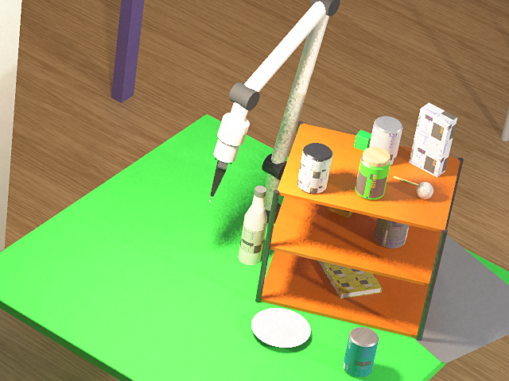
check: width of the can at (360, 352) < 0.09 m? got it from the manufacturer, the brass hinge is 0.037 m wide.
yes
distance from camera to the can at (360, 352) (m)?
4.91 m
